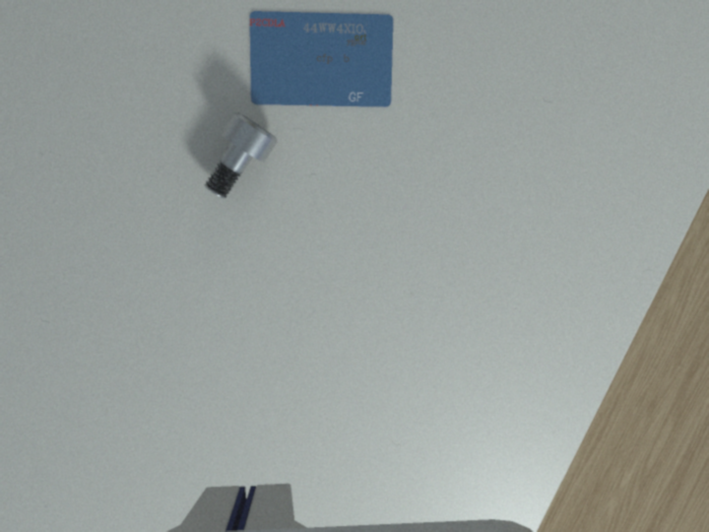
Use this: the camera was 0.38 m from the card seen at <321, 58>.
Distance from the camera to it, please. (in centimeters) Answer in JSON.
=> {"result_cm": 38}
